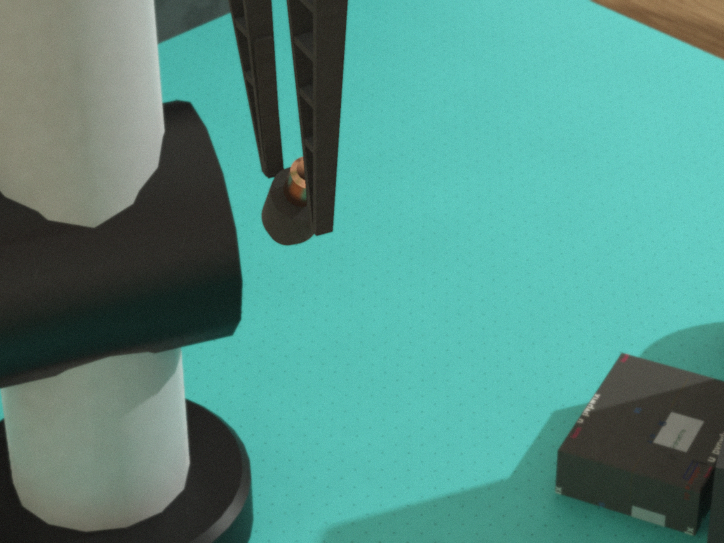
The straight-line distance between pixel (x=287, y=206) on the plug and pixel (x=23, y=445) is 42.2 cm.
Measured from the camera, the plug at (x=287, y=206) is 55.4 cm away.
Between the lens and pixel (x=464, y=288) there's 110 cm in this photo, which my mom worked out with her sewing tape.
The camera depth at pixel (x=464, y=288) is 110 cm.
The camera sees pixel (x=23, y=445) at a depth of 88.7 cm.
